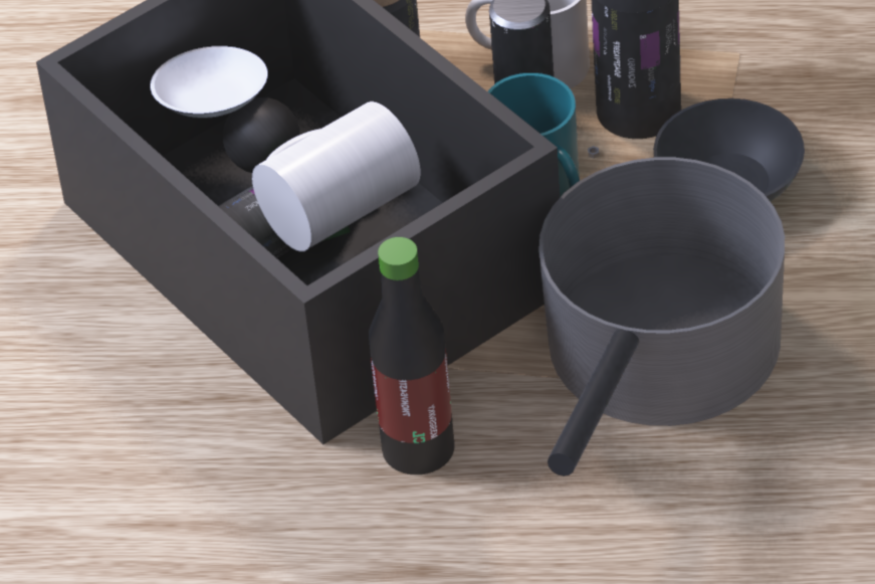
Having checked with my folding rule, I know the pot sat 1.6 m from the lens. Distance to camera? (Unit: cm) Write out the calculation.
Depth = 160.0 cm (your figure)
No estimate is needed, so the answer is 160.0 cm.
